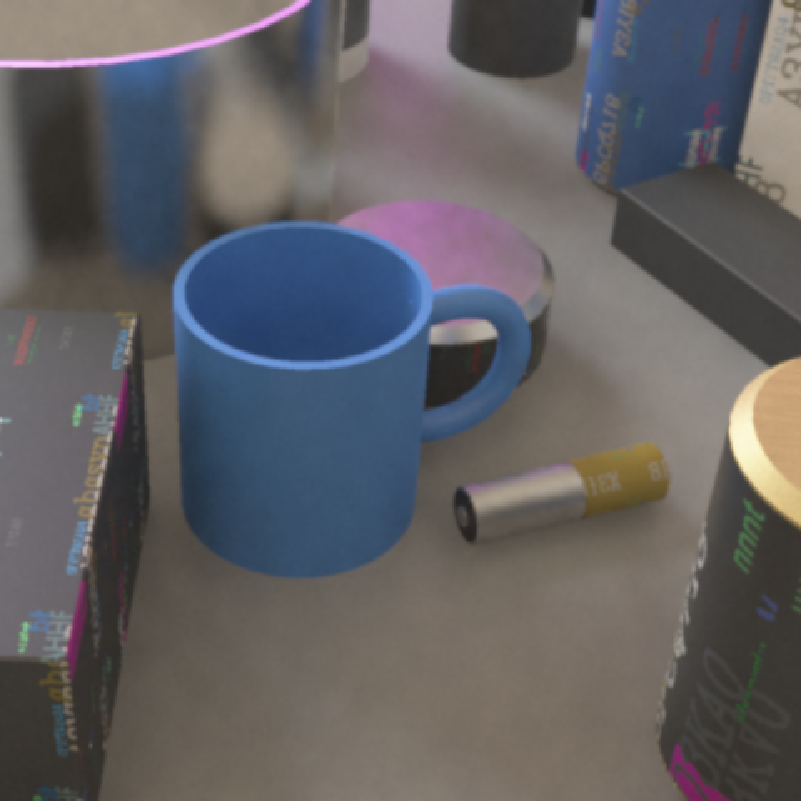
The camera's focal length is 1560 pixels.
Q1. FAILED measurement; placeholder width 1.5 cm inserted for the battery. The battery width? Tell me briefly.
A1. I'd put it at 1.8 cm.

